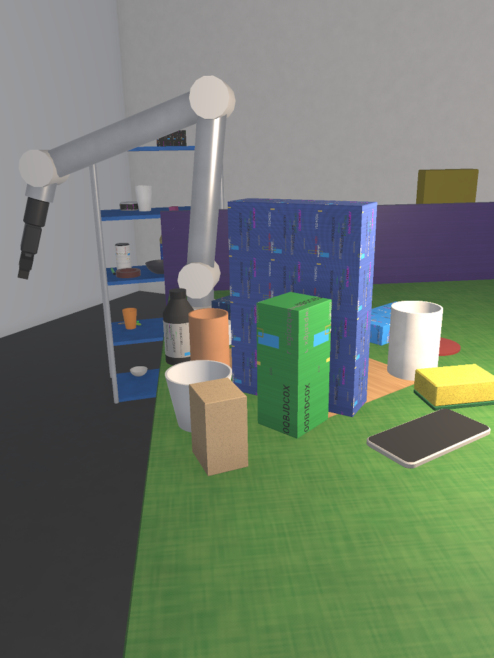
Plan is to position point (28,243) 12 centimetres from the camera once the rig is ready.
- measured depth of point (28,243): 123.6 centimetres
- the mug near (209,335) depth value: 89.2 centimetres
